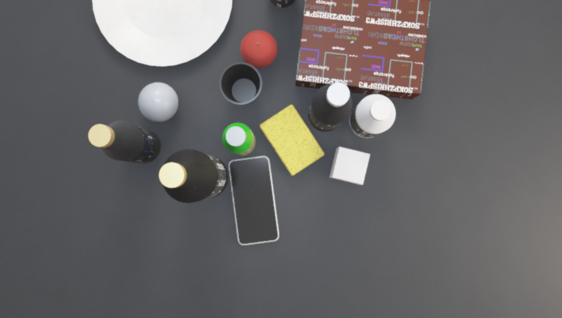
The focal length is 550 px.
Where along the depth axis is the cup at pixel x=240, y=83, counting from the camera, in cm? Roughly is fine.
Somewhere near 96 cm.

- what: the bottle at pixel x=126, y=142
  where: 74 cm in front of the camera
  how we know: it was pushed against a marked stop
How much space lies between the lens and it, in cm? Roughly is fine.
That's given as 74 cm.

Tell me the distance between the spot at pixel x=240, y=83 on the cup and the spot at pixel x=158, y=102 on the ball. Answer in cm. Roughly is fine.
14 cm

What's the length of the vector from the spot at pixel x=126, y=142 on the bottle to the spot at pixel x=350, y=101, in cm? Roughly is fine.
I get 31 cm.

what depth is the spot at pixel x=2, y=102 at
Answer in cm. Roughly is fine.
It's 90 cm away.

